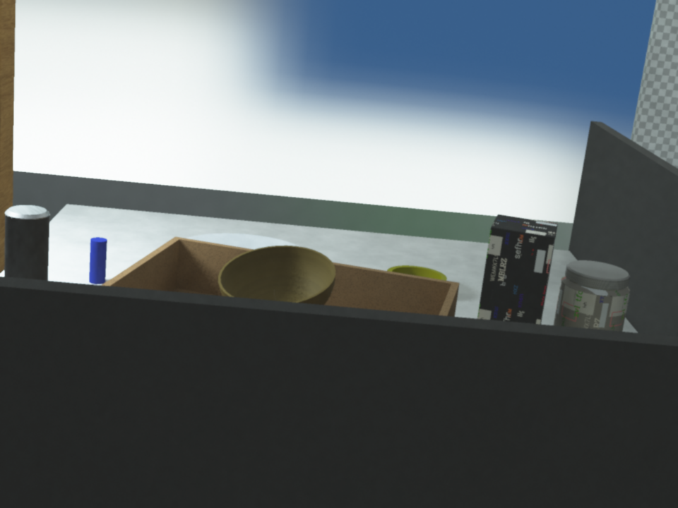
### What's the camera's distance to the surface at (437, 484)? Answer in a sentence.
Measured from the camera, the surface at (437, 484) is 73.1 cm away.

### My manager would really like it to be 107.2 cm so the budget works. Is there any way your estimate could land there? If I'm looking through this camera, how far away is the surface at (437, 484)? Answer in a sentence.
Relative to the camera, the surface at (437, 484) sits at a depth of 73.1 cm.

